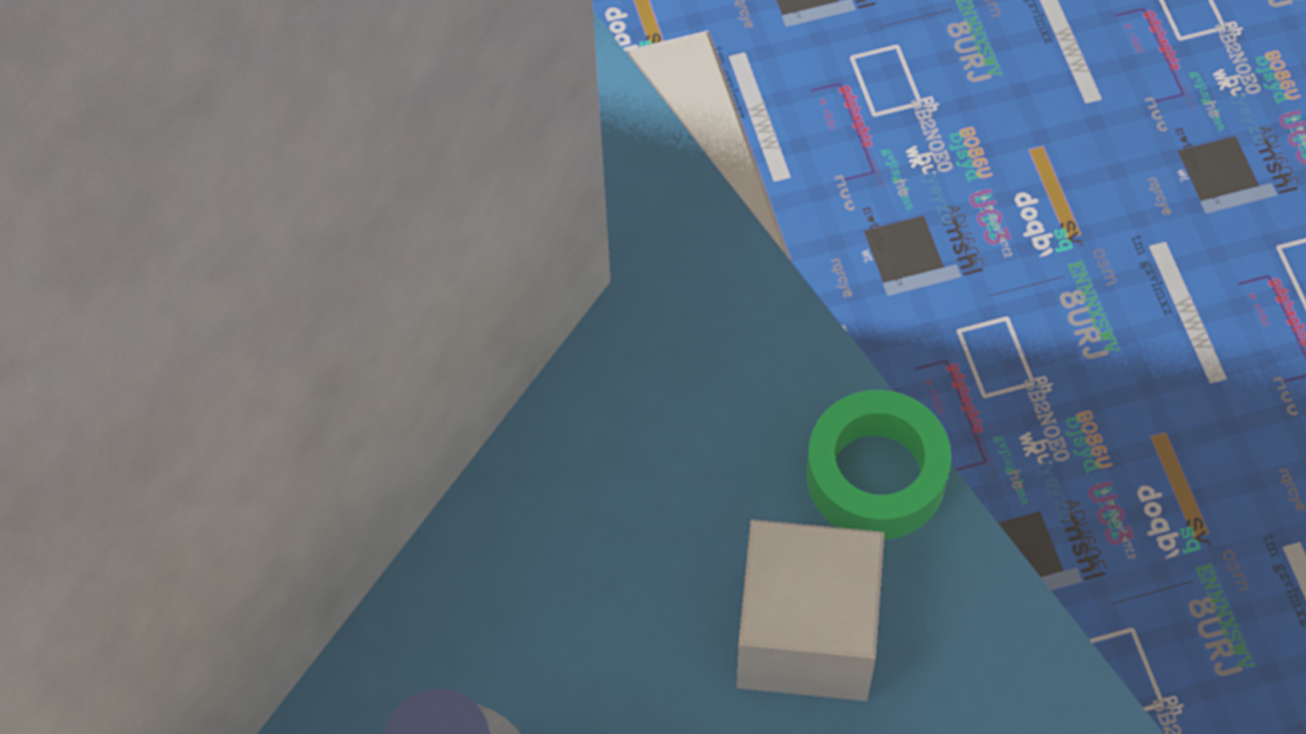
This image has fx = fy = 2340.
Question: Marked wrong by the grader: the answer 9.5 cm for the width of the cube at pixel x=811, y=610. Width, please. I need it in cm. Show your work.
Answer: Distance ≈ 77.2 cm
Edge pixels: (744, 604), (877, 616)
Size in pixels = √((877 - 744)² + (616 - 604)²) = 134 px
Real size = distance × size in pixels / focal length = 77.2 × 134 / 2340 = 4.4 cm
